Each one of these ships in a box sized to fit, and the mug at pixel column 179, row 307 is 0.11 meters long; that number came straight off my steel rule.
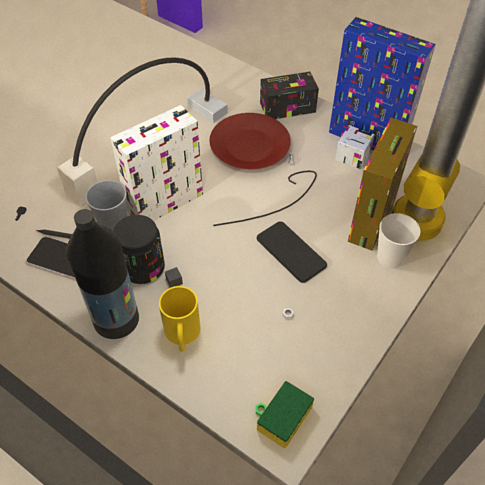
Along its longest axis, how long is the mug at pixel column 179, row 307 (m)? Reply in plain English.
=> 0.11 meters end to end.
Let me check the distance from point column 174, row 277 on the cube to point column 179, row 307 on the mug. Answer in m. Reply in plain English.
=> 0.071 meters
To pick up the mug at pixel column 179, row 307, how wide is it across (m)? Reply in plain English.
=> 0.065 meters wide.
